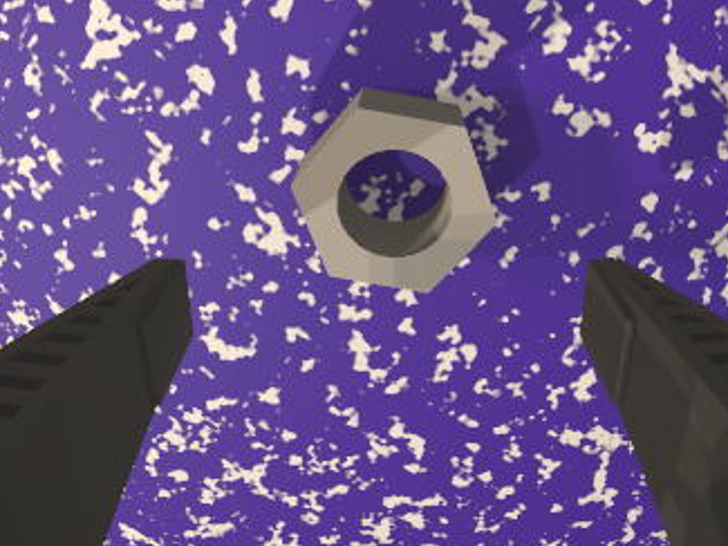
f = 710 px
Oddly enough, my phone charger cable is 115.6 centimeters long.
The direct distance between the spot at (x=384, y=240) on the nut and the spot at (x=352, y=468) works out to 8.2 centimeters.
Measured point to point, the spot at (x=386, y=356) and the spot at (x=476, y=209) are 5.8 centimeters apart.
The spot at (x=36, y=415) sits 7.6 centimeters from the camera.
